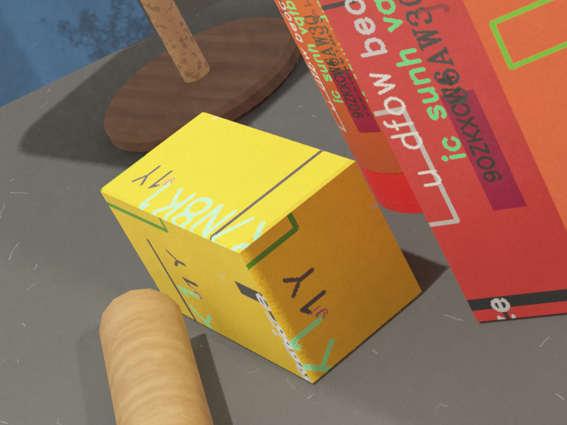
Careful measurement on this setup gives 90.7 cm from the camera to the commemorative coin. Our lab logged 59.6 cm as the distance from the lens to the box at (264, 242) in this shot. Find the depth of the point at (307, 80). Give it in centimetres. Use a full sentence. The camera sees the point at (307, 80) at a depth of 83.7 cm.
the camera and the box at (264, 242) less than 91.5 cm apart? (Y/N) Y
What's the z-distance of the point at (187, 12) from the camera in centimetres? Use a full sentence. The distance between the lens and the point at (187, 12) is 266.7 cm.
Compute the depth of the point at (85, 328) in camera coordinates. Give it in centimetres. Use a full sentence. The point at (85, 328) sits 73.1 cm from the camera.
